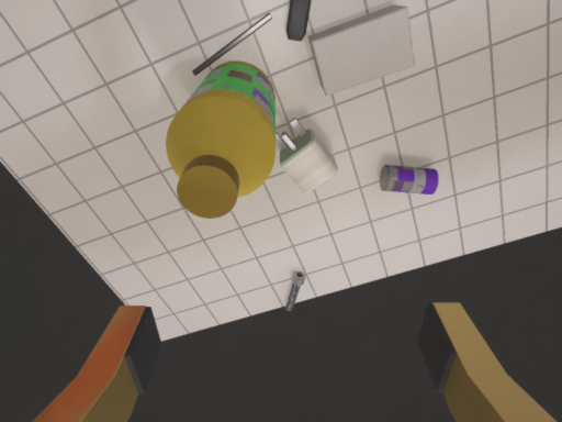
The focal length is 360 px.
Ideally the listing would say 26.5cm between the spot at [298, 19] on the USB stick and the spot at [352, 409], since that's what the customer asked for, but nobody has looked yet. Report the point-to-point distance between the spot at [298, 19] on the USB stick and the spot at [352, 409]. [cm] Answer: 203.3 cm
